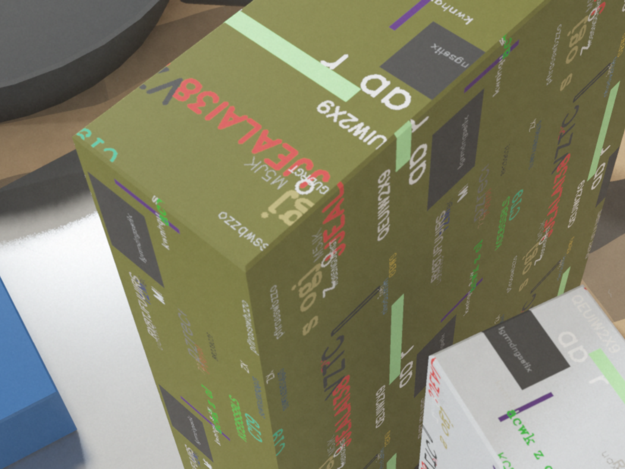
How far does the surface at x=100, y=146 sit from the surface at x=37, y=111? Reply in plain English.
Taking depth into account, the surface at x=37, y=111 and the surface at x=100, y=146 are 11.6 inches apart.
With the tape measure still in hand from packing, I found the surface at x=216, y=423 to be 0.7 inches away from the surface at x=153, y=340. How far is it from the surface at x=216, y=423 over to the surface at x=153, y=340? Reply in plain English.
The surface at x=216, y=423 and the surface at x=153, y=340 are 0.7 inches apart.
